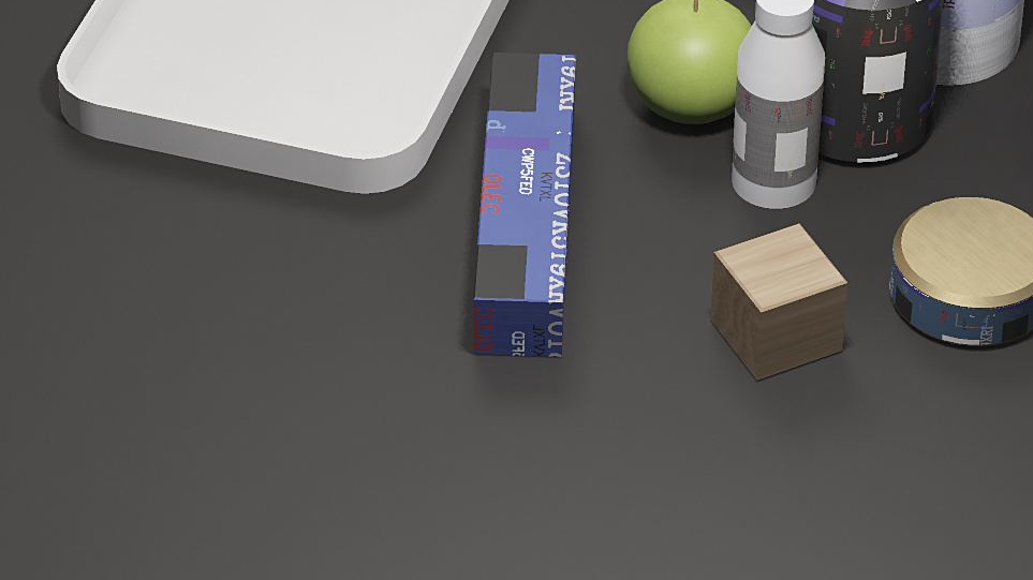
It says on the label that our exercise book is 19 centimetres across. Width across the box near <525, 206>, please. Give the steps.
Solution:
Distance from the camera ≈ 213.1 cm
Edge pixels: (480, 202), (569, 206)
Apparent span = √((569 − 480)² + (206 − 202)²) = 89 px
Focal length ≈ 4100 px
True span = distance from the camera × apparent span ÷ focal length = 213.1 × 89 ÷ 4100 = 4.6 cm
